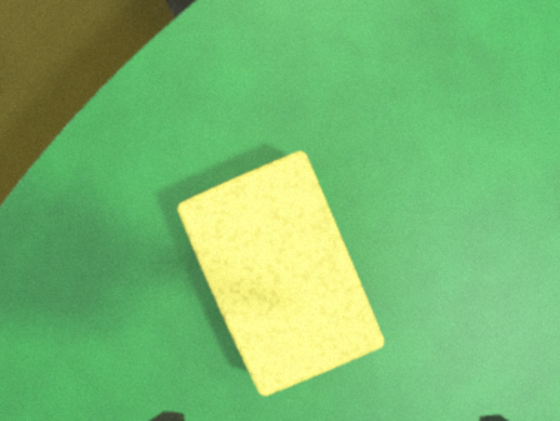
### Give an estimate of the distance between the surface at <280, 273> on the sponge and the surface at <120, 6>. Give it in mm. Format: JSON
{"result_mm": 703}

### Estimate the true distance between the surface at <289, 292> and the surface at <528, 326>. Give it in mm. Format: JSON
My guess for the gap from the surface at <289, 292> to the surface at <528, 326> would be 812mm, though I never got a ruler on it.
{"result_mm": 149}

